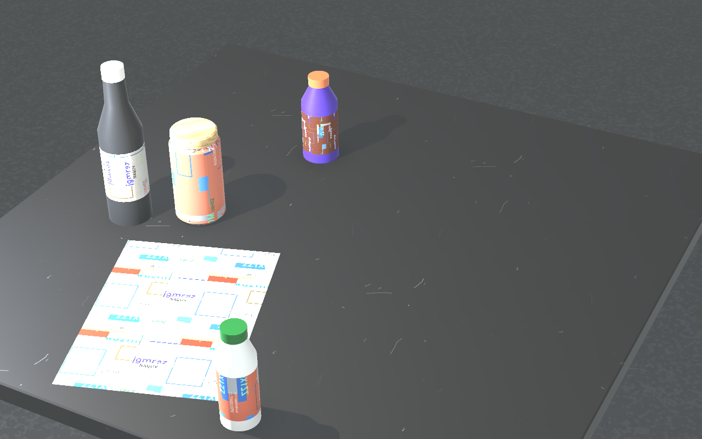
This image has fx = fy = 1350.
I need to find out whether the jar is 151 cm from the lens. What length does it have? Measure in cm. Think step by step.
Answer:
Depth ≈ 182.4 cm
Endpoints: (192, 118), (201, 224)
Apparent span = √((201 − 192)² + (224 − 118)²) = 106 px
Real span = depth × apparent span / focal length = 182.4 × 106 / 1350 = 14.3 cm
